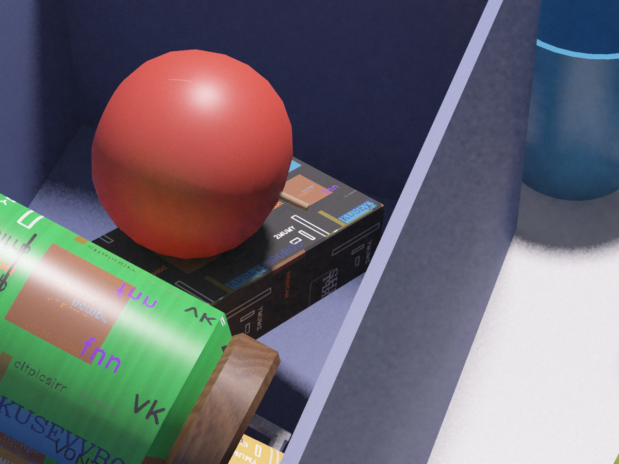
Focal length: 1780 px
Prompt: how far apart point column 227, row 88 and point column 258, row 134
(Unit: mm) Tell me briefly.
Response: The distance is about 17 mm.

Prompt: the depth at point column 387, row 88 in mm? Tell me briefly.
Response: About 703 mm from the camera.

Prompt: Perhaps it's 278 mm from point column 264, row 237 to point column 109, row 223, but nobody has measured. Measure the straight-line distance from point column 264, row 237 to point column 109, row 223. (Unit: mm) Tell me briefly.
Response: They're about 154 mm apart.

